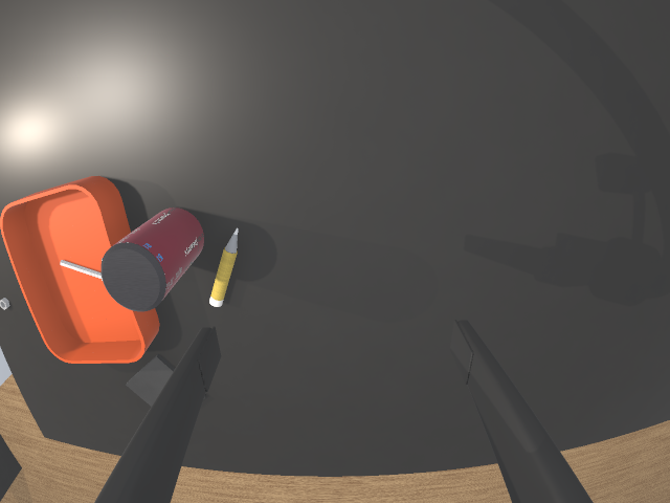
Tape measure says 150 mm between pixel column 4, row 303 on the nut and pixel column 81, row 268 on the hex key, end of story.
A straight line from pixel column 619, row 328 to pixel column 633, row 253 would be 96 mm long.
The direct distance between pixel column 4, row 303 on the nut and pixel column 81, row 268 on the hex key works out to 150 mm.
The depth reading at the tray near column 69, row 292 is 343 mm.
